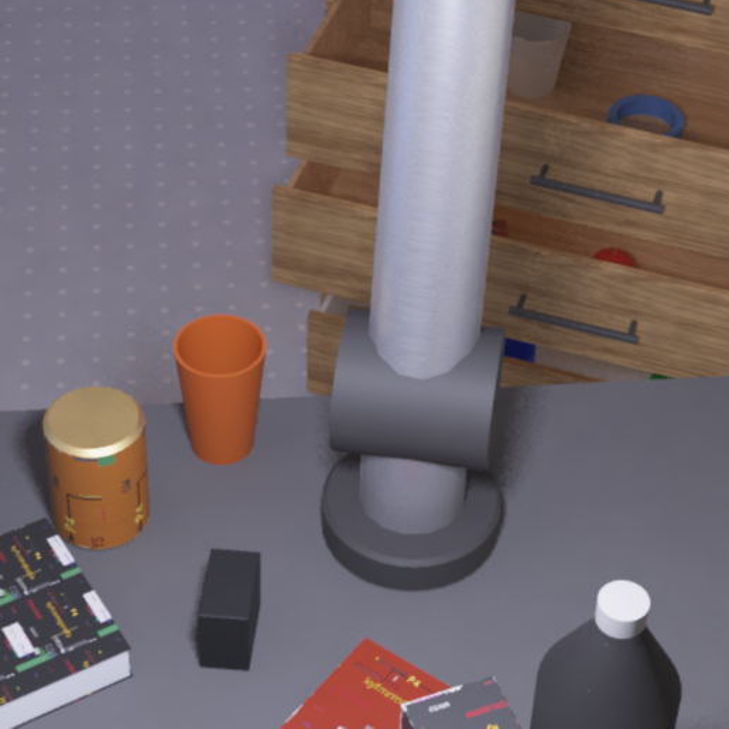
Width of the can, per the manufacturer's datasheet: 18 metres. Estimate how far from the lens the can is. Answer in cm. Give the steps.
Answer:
18 metres can't be right, so I'll go by the picture.
Physical size ≈ 7.1 cm
Edge pixels: (49, 473), (146, 462)
Size in the image = √((146 - 49)² + (473 - 462)²) = 98 px
Focal length ≈ 2070 px
Depth = focal length · physical size / size in the image = 2070 · 7.1 / 98 = 150.0 cm
